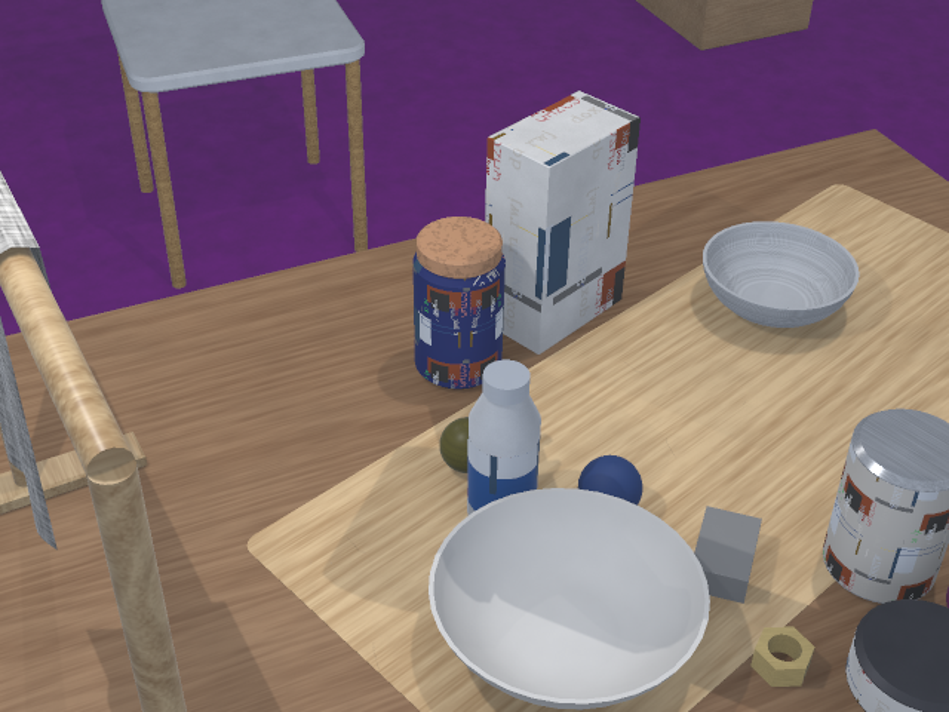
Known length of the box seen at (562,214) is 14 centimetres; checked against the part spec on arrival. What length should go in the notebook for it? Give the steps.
Real size = 14.0 cm (from the question)
There's nothing to calculate: the length is 14.0 cm.
